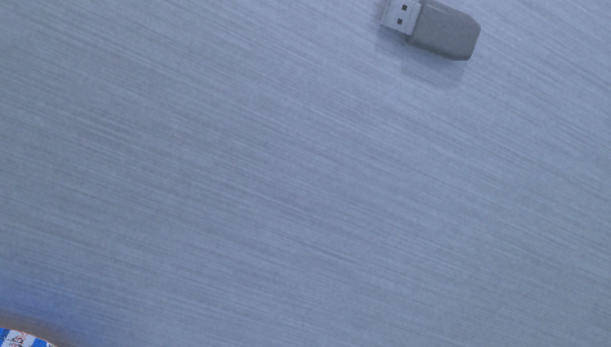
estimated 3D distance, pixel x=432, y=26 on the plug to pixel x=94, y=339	172 mm
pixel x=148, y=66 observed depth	223 mm
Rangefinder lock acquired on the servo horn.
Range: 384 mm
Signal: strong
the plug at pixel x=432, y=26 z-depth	224 mm
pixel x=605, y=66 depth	250 mm
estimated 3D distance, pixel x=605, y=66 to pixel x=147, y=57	183 mm
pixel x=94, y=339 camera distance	247 mm
